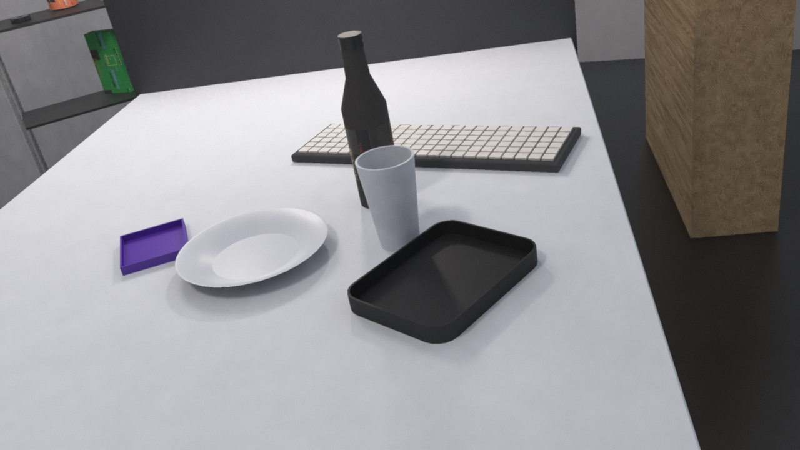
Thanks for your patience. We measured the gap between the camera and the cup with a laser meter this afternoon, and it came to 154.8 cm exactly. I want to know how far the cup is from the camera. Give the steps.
Depth ≈ 154.8 cm (from the question)
So the depth is 154.8 cm.
